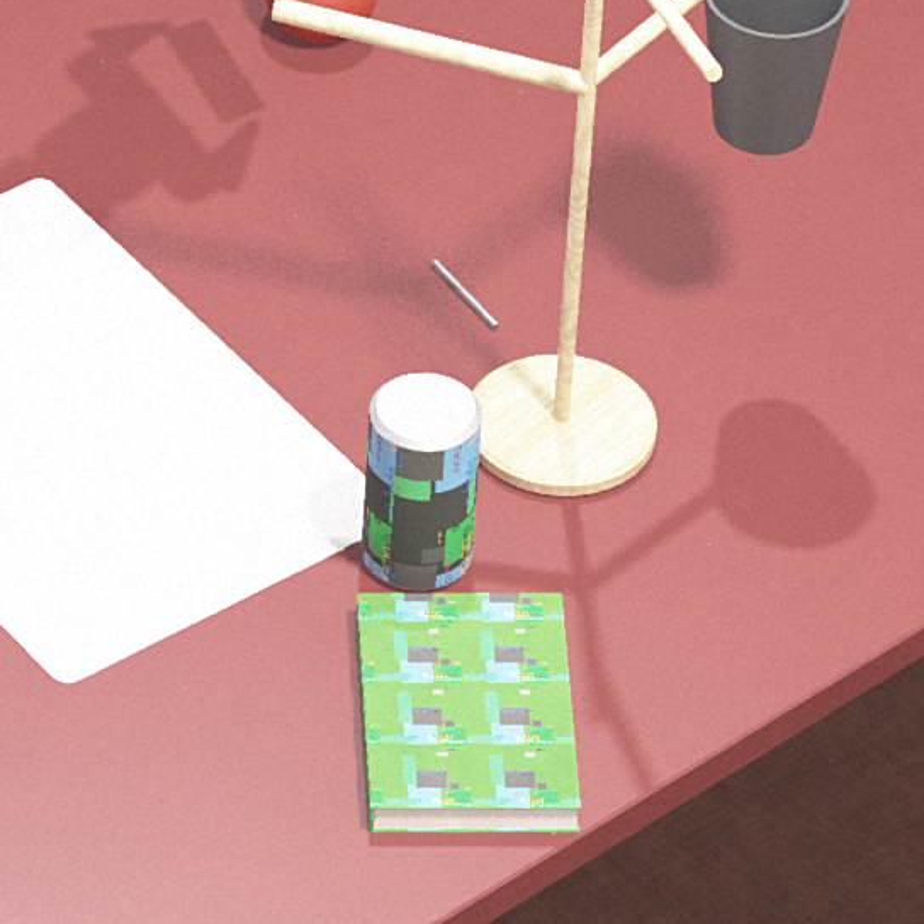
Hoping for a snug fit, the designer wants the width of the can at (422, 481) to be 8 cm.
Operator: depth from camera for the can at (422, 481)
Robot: approx. 493 cm
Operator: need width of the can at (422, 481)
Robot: approx. 6 cm
